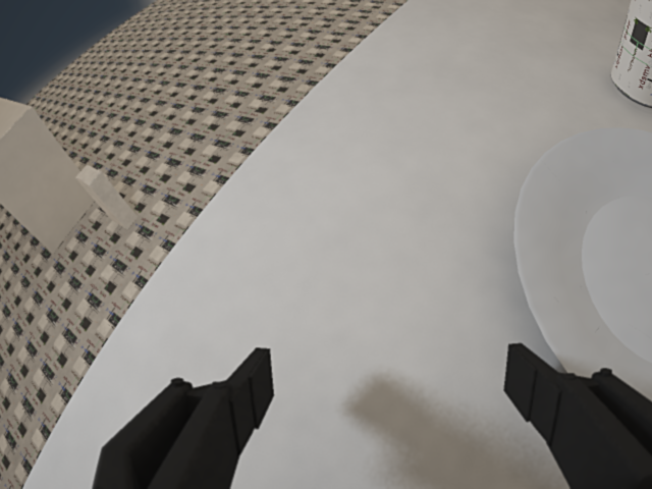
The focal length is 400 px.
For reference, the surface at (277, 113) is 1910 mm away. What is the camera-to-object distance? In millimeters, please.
1910
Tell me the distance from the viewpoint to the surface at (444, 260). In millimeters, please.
216
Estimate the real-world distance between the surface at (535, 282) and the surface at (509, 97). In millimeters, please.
185
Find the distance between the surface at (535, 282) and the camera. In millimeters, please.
174
